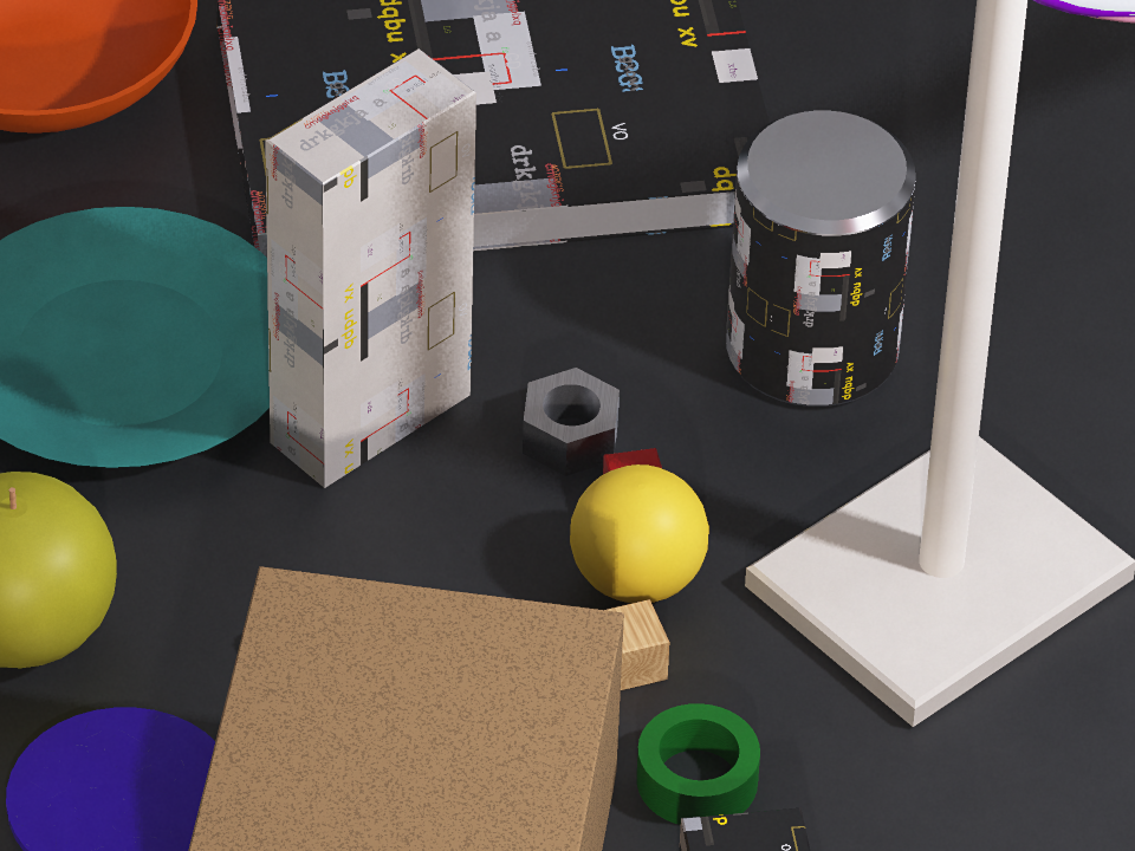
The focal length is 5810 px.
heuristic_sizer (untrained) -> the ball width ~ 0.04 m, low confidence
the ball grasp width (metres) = 0.06
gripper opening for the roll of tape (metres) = 0.05
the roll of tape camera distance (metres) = 2.32
